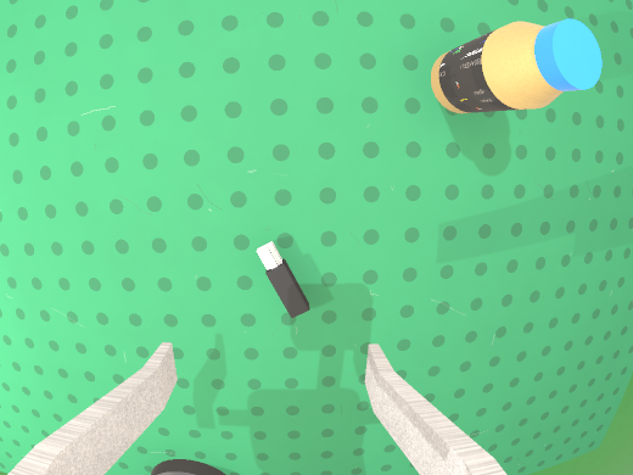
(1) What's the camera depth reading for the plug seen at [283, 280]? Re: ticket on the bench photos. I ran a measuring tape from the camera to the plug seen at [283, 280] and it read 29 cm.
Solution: 29 cm
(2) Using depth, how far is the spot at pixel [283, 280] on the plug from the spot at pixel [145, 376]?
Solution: 14.8 cm
